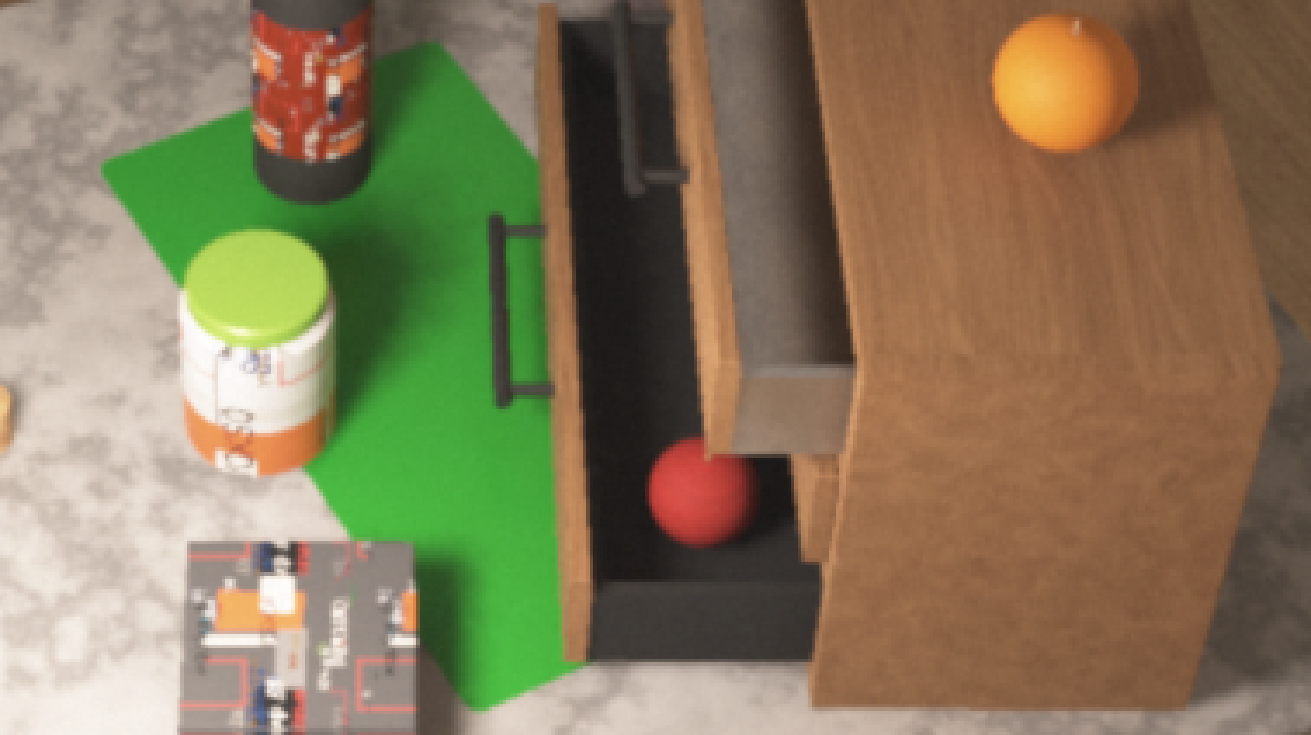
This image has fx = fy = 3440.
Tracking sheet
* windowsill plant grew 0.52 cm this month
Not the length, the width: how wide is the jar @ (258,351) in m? Around 0.09 m.
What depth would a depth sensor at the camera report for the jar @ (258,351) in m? Around 1.94 m.
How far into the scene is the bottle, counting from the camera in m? Around 2.07 m.
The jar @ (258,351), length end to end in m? Around 0.14 m.
